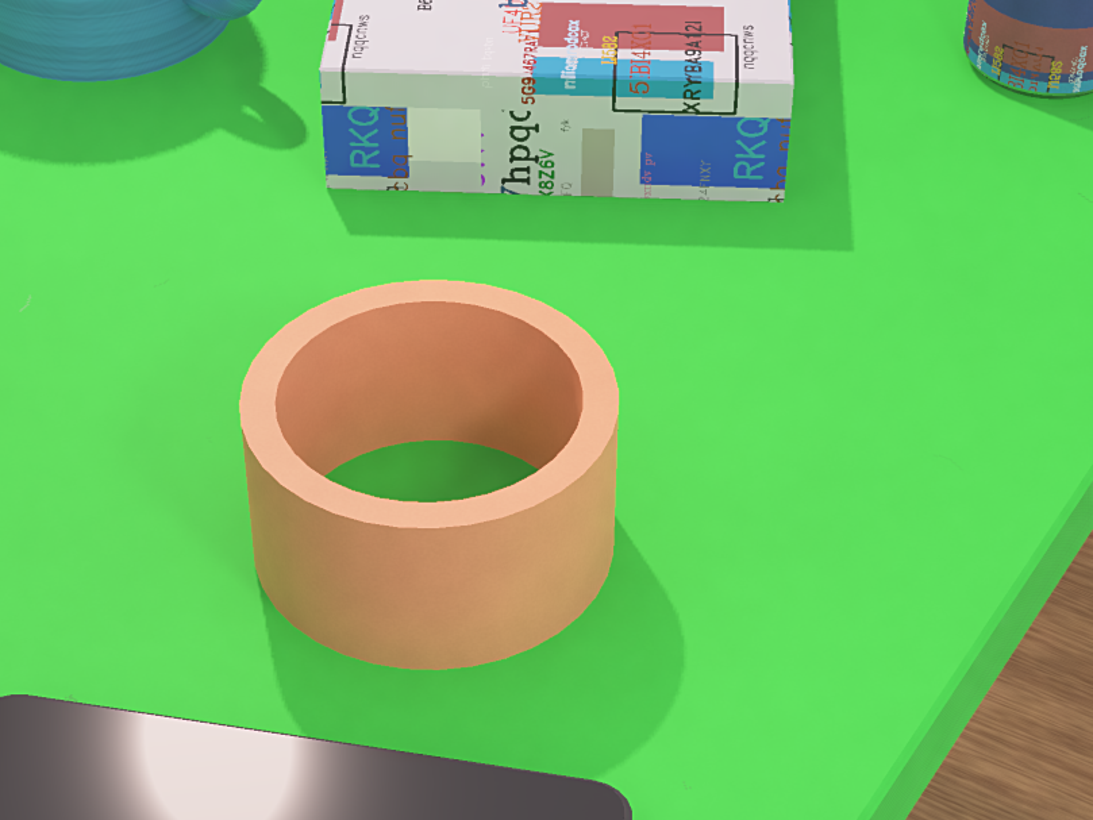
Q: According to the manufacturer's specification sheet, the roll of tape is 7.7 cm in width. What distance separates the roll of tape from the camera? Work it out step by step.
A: Actual span = 7.7 cm (as stated)
Opposite edges: (246, 474), (615, 474)
Span in pixels = 615 - 246 = 369 px
Focal length ≈ 2540 px
Depth = focal length · actual span / span in pixels = 2540 · 7.7 / 369 = 53.0 cm
